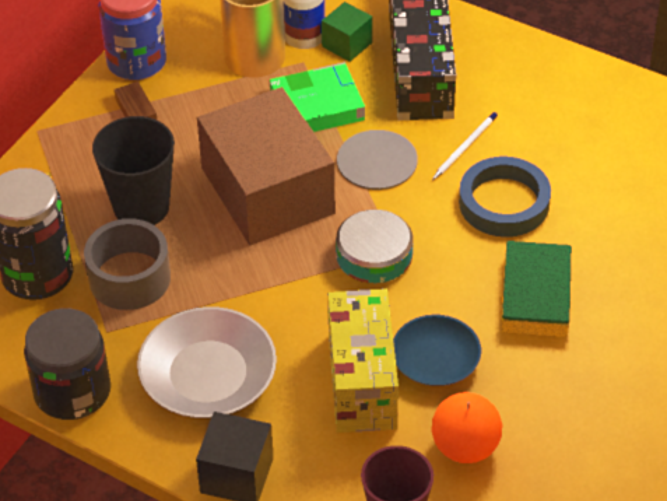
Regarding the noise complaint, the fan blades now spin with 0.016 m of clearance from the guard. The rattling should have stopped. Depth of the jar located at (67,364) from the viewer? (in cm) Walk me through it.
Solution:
Real span: about 8.1 cm
Edges: (28, 372), (105, 355)
Span in pixels = sqrt((105 - 28)^2 + (372 - 355)^2) = 79 px
Focal length: about 1880 px
Depth = focal length * real span / span in pixels = 1880 * 8.1 / 79 = 192.8 cm
